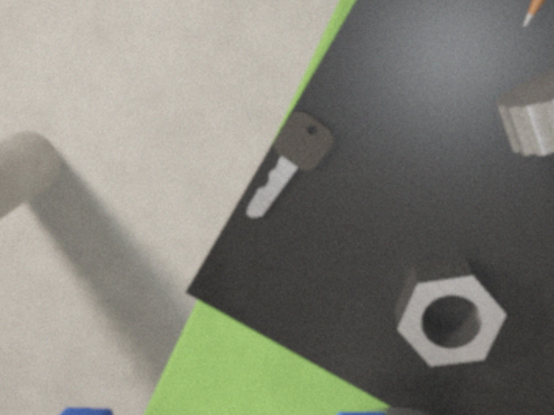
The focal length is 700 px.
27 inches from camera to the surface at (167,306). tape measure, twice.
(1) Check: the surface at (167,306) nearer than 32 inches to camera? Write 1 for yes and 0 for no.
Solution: 1
